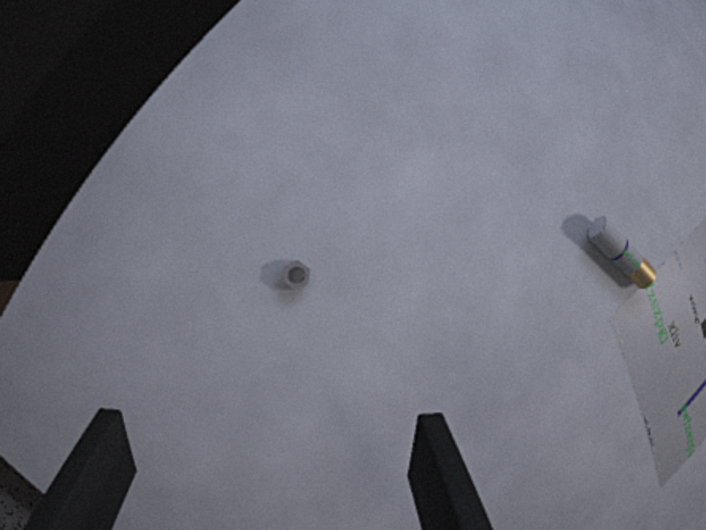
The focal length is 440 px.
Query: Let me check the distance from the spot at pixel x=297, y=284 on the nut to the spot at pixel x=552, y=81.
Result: 25.4 centimetres
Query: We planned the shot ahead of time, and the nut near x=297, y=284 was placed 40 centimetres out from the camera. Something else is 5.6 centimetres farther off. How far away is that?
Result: 45.6 centimetres
